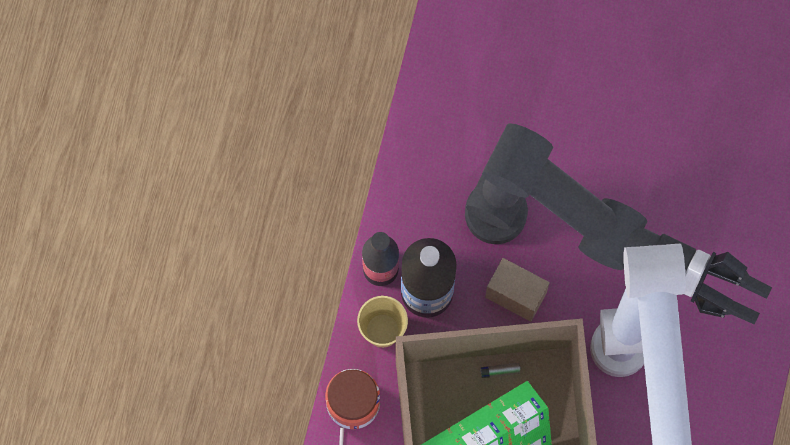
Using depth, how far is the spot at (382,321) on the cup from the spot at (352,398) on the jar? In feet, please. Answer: 0.6 ft
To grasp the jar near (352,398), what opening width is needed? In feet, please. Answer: 0.3 ft
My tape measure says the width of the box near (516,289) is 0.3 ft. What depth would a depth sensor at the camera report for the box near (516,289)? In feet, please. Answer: 15.8 ft
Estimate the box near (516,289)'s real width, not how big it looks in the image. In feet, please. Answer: 0.3 ft
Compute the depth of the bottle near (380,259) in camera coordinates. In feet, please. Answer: 15.6 ft
